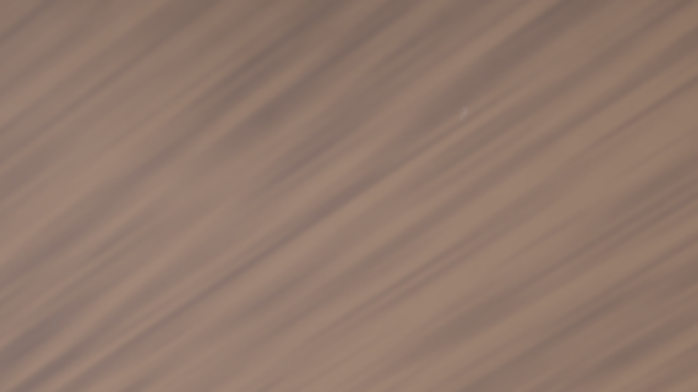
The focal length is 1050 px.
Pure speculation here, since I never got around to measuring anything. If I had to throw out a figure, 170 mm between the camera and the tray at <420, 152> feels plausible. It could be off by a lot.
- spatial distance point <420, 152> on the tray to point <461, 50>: 16 mm
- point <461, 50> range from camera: 141 mm
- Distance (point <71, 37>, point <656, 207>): 86 mm
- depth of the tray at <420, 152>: 148 mm
